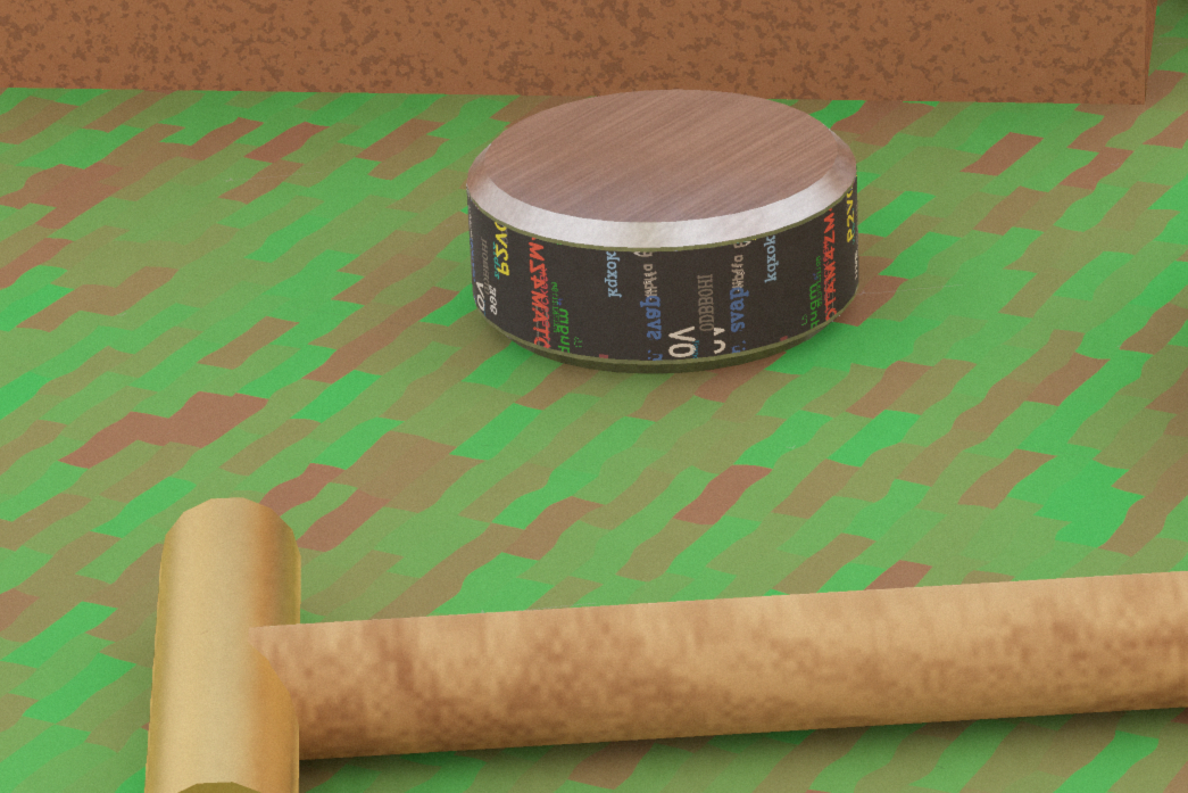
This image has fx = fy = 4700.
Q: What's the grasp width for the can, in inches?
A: 3.3
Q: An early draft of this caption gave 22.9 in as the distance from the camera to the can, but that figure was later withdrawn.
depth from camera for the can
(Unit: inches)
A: 38.9
